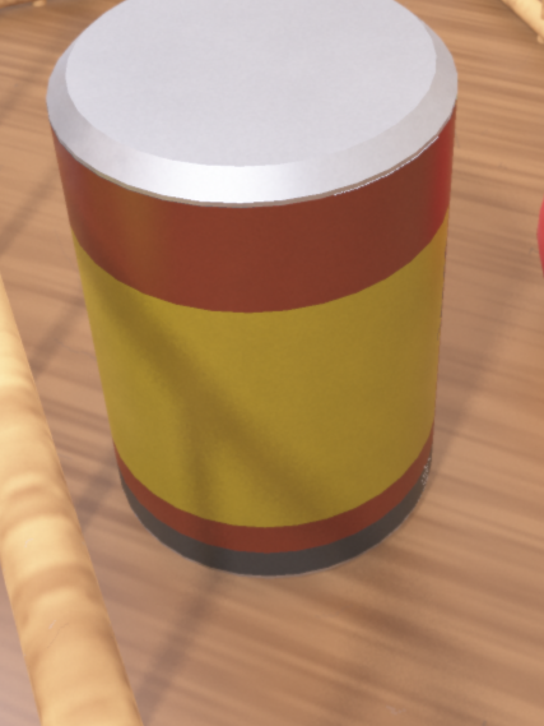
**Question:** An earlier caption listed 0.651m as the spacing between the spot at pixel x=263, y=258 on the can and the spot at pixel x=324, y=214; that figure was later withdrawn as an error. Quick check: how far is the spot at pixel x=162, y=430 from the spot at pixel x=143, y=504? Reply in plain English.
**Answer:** Measured in 3D, the distance from the spot at pixel x=162, y=430 to the spot at pixel x=143, y=504 is 0.034m.

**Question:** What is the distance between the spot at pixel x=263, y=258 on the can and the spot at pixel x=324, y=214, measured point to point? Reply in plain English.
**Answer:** The vector from the spot at pixel x=263, y=258 on the can to the spot at pixel x=324, y=214 has a length of 0.013m.

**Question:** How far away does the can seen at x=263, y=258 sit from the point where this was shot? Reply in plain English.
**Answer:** The can seen at x=263, y=258 has a depth from the camera of 0.198m.

